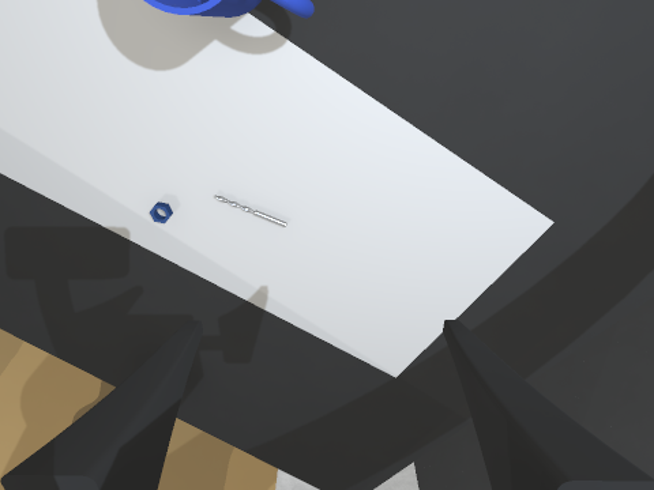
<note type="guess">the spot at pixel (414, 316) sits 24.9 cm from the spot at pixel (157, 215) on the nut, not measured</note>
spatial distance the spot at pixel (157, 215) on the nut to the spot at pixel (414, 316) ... 26.2 cm
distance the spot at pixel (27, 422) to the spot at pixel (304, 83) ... 62.6 cm
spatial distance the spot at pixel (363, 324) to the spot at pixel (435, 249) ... 10.6 cm
